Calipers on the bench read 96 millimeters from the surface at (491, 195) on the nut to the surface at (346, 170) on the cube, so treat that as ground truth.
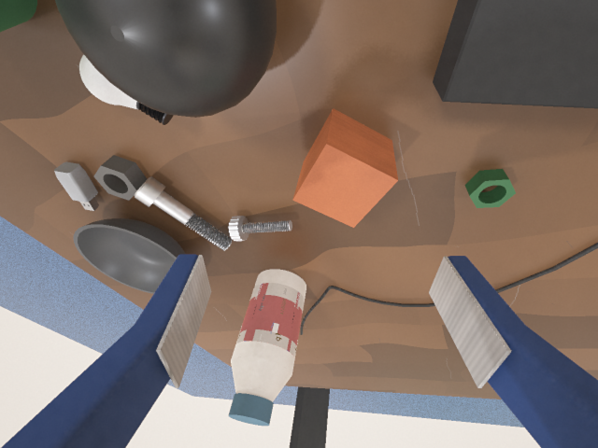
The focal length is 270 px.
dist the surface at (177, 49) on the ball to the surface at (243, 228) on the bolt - 138 millimeters.
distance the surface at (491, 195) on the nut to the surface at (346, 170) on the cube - 96 millimeters.
